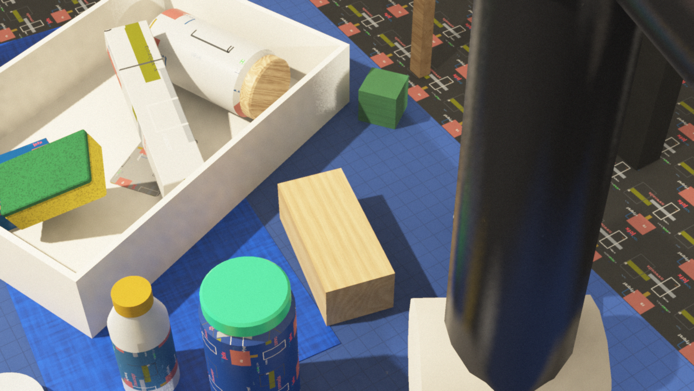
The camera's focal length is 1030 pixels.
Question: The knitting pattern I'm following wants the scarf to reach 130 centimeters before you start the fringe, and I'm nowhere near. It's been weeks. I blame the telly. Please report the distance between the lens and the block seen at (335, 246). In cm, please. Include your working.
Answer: Physical size ≈ 7.3 cm
Edges: (298, 261), (372, 229)
Size in the image = √((372 - 298)² + (261 - 229)²) = 81 px
Distance from the camera = focal length × physical size / size in the image = 1030 × 7.3 / 81 = 92.8 cm
